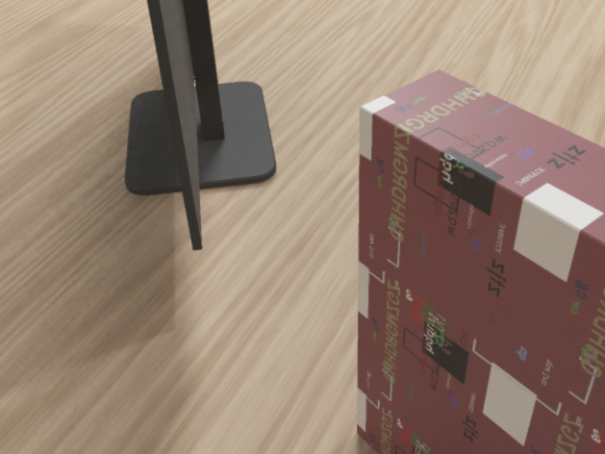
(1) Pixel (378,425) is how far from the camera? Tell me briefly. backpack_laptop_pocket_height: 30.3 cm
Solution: Pixel (378,425) has a depth from the camera of 53.1 cm.
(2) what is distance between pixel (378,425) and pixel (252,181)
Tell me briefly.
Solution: Measured in 3D, the distance from pixel (378,425) to pixel (252,181) is 36.1 cm.
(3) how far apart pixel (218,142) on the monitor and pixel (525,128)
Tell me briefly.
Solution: A straight line from pixel (218,142) on the monitor to pixel (525,128) would be 55.1 cm long.
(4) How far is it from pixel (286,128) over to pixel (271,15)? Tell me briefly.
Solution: The segment joining pixel (286,128) and pixel (271,15) has a length of 32.8 cm.
